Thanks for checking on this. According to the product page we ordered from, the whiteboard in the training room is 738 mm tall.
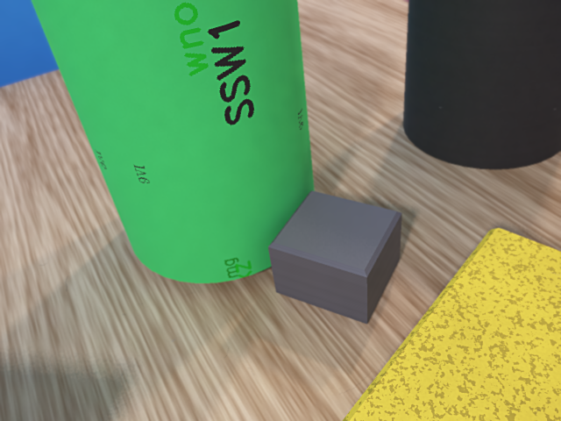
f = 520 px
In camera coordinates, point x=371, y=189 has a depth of 225 mm.
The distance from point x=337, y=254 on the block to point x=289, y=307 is 31 mm.
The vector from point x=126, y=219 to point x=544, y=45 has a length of 162 mm.
